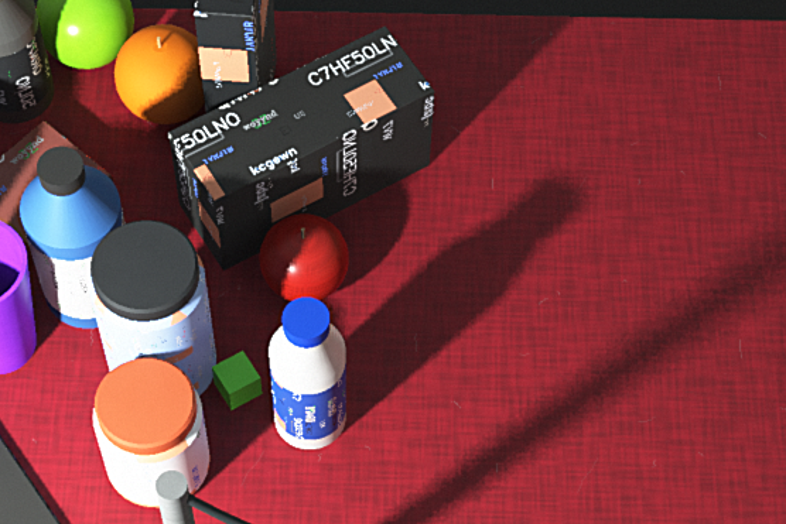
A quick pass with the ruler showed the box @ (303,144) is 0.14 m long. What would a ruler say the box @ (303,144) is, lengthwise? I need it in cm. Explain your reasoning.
Actual size ≈ 14.0 cm, as given
So the length is 14.0 cm.
